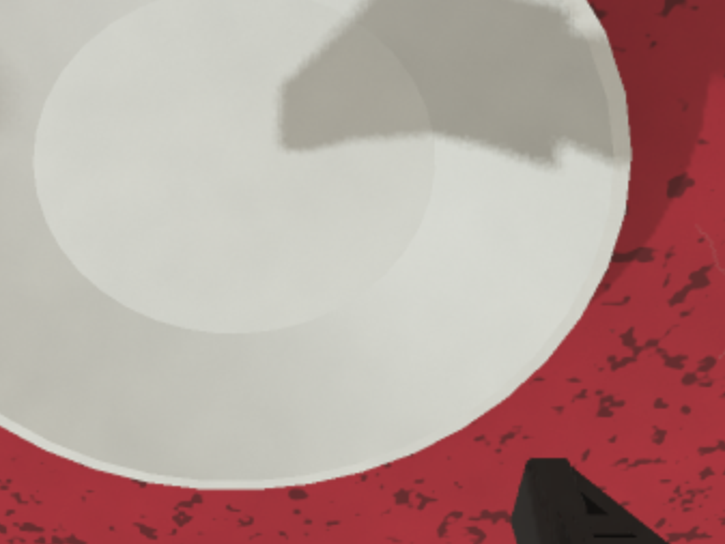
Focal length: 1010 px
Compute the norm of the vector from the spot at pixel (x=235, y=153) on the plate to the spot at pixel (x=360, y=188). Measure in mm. 27 millimetres
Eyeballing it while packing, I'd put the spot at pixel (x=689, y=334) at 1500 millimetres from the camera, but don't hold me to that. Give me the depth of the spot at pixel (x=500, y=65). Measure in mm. 184 millimetres
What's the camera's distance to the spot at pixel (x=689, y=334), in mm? 247 millimetres
